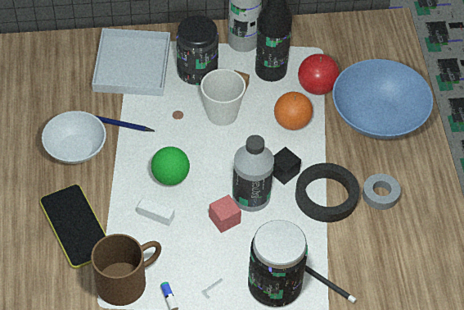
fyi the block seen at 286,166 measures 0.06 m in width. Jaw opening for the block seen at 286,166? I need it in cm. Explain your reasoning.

Physical size: about 6.0 cm (as stated)
No estimate is needed, so the answer is 6.0 cm.
